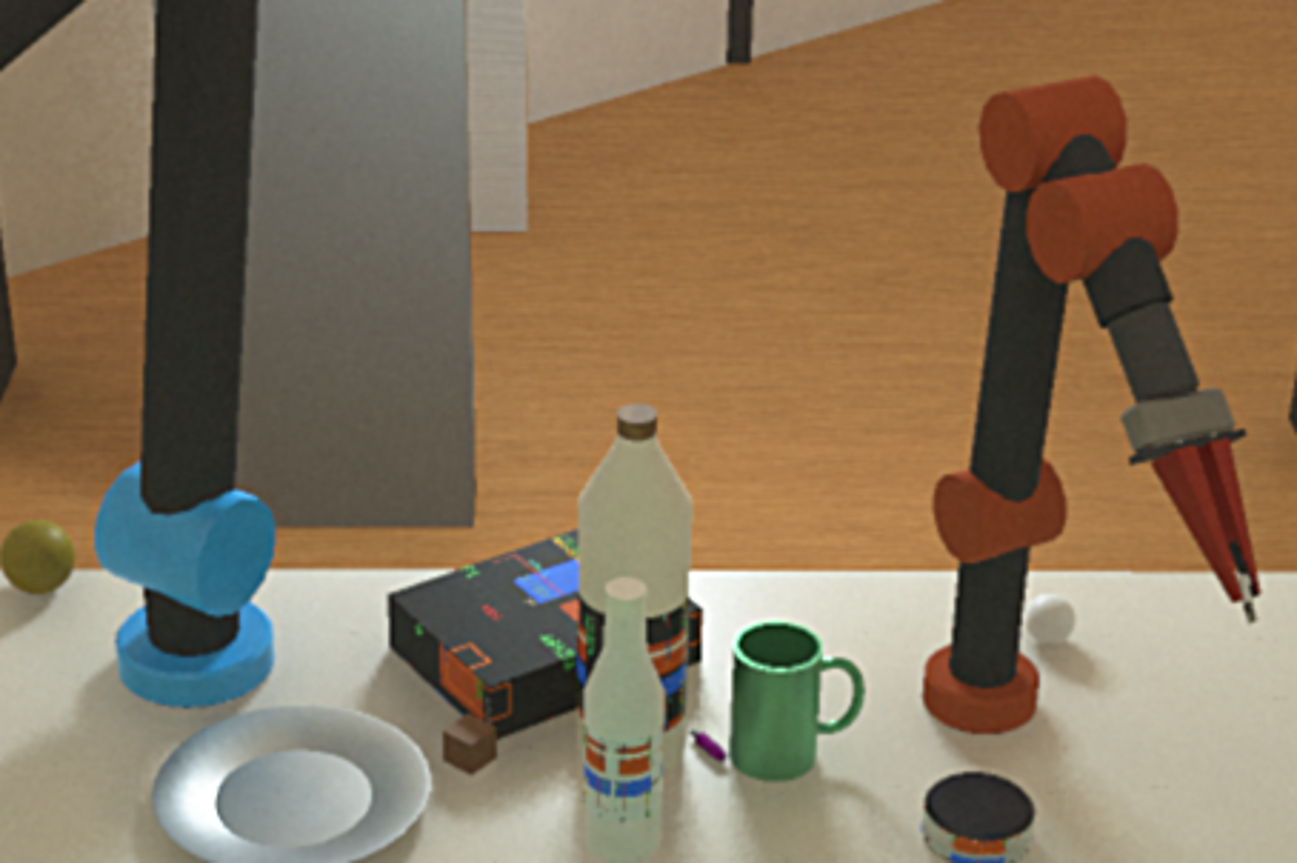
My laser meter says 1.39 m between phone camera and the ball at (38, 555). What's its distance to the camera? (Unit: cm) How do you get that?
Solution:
Distance: about 139.0 cm (your figure)
There's nothing to calculate: the depth is 139.0 cm.
